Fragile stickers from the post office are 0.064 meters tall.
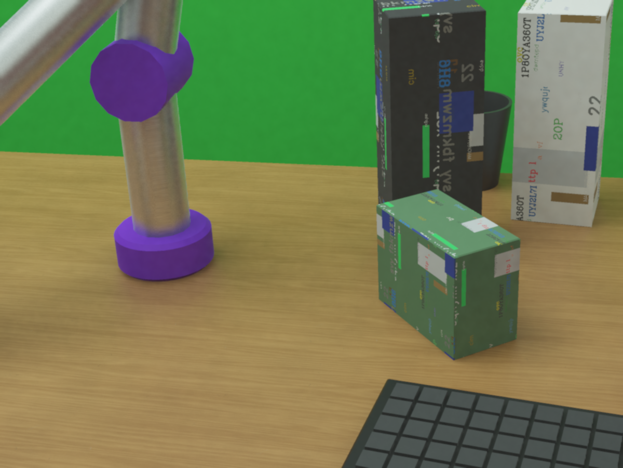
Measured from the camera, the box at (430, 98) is 0.841 meters away.
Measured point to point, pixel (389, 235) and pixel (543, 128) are 0.21 meters apart.
